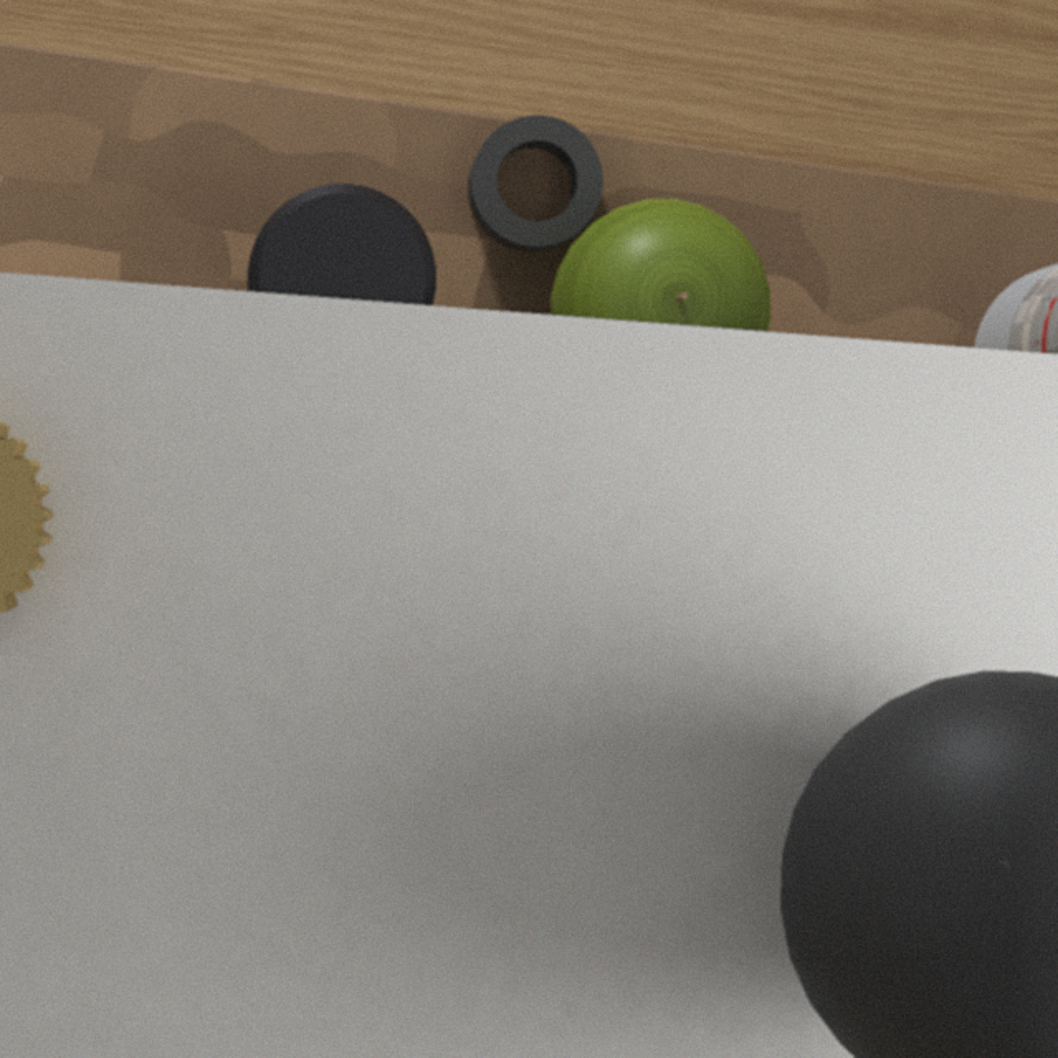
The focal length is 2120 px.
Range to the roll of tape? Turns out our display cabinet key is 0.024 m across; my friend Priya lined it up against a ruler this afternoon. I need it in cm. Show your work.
Actual span ≈ 5.5 cm
Edges: (485, 232), (583, 134)
Span in pixels = sqrt((583 - 485)^2 + (232 - 134)^2) = 139 px
Depth = focal length * actual span / span in pixels = 2120 * 5.5 / 139 = 83.9 cm
